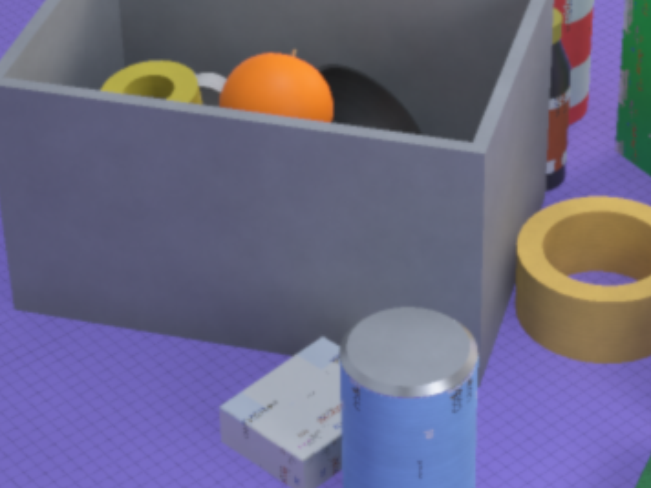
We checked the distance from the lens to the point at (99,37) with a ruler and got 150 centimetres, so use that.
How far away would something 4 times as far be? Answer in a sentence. That comes to 600 centimetres.
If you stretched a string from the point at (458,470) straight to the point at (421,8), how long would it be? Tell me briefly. 36.1 centimetres
